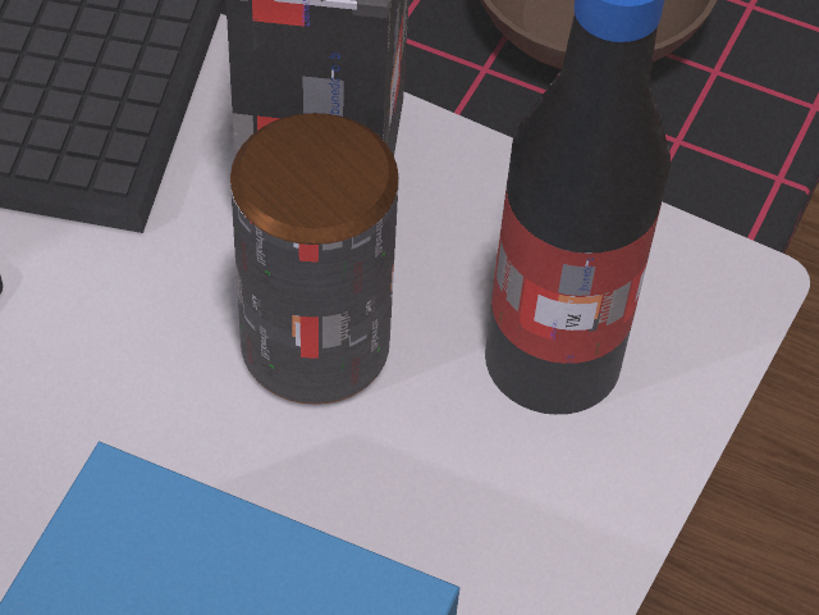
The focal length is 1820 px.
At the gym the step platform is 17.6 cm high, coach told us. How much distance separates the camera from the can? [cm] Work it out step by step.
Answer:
True span ≈ 6.3 cm
Endpoints: (236, 258), (393, 258)
Span in the image = 393 - 236 = 157 px
Depth = focal length · true span / span in the image = 1820 · 6.3 / 157 = 73.0 cm
